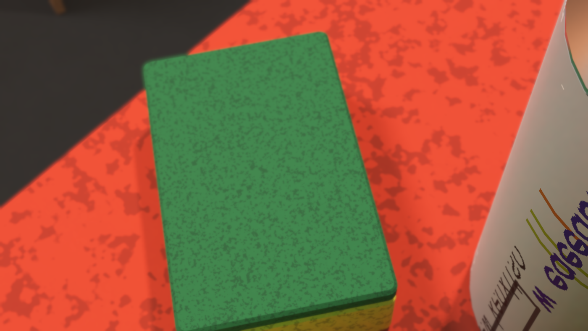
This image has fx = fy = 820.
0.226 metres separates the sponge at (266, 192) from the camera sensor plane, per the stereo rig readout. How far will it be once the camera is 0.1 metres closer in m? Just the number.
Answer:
0.126
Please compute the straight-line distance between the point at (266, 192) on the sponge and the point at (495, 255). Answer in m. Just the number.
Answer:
0.064
